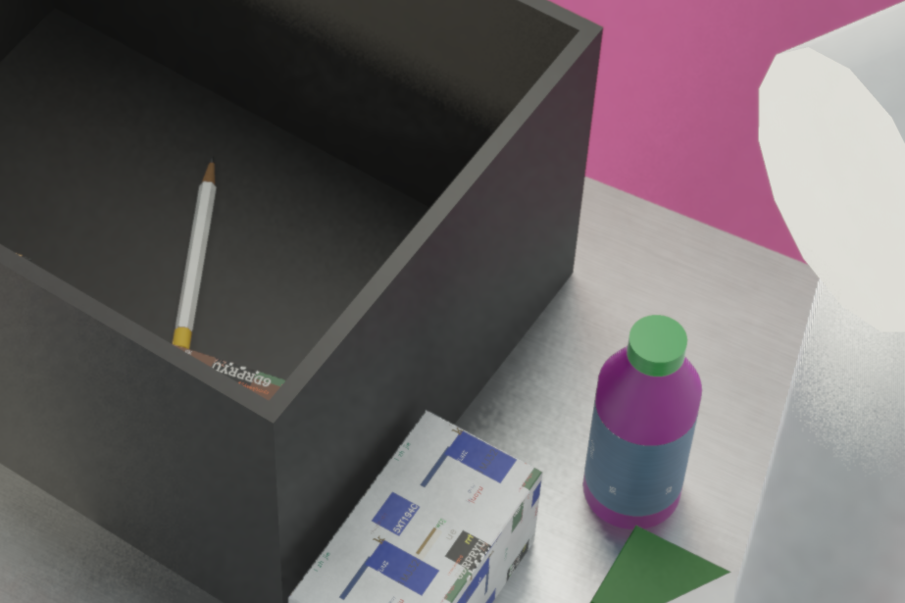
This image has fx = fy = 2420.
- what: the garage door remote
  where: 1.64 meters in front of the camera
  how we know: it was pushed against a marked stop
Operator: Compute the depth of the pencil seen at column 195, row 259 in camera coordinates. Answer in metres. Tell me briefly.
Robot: The pencil seen at column 195, row 259 has a depth from the camera of 1.45 meters.
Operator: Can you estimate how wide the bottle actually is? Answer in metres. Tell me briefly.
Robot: The physical width of the bottle comes out to 0.05 meters.
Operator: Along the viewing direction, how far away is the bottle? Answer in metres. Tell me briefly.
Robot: Seen from the camera, the bottle lies at a depth of 1.26 meters.
